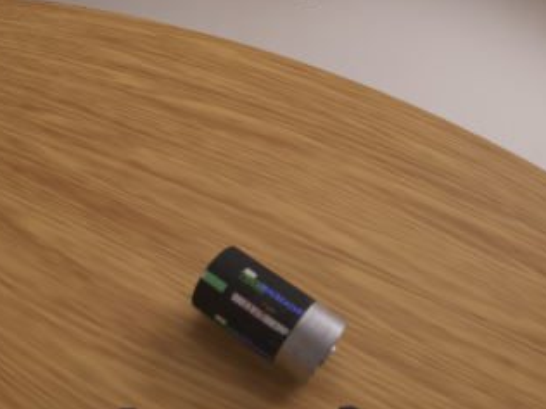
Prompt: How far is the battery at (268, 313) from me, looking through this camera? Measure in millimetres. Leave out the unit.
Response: 177

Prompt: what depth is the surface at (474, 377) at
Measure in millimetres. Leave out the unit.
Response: 204

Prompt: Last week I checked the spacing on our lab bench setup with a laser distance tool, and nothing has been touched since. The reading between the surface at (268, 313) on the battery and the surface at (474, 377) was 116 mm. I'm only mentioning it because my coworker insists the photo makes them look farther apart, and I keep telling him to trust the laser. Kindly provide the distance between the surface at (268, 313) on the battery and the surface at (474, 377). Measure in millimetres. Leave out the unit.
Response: 116

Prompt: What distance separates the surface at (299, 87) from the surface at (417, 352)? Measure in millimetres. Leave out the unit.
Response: 217

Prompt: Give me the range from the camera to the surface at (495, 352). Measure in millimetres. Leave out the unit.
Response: 215

